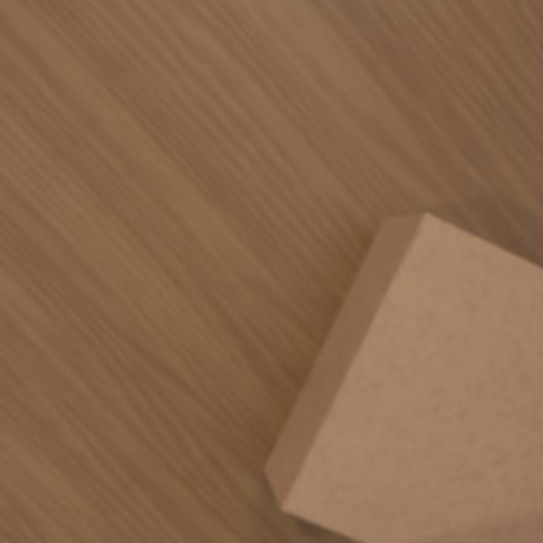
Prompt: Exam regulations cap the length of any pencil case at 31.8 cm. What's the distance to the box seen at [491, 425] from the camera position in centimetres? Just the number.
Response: 15.3

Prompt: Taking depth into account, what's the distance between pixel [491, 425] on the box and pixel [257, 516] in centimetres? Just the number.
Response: 7.2

